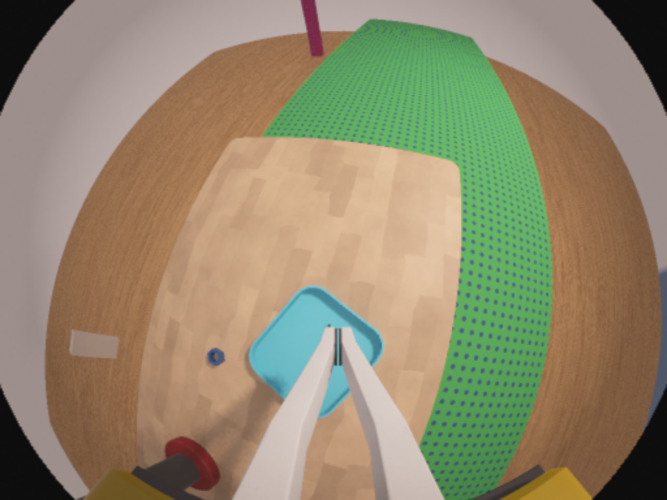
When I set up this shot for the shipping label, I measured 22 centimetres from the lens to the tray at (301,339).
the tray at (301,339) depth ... 22 centimetres
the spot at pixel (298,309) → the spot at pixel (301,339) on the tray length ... 3 centimetres
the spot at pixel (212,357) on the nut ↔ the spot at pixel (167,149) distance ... 259 centimetres
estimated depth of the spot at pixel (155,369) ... 22 centimetres
